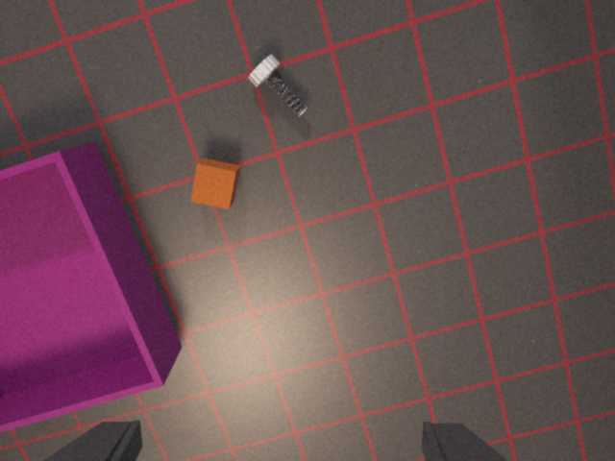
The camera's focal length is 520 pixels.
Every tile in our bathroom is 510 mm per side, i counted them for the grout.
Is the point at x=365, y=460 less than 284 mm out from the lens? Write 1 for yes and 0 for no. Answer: 0
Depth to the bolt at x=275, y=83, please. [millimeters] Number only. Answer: 300
